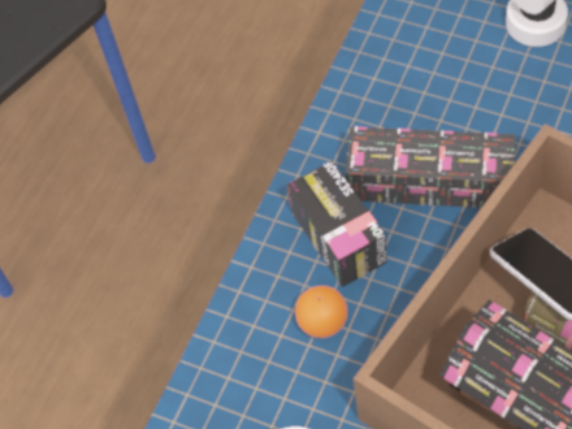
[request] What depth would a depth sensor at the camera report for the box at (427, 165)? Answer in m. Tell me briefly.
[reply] Measured from the camera, the box at (427, 165) is 1.43 metres away.
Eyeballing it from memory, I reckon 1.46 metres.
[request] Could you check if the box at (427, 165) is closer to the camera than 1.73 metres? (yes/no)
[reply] Yes.
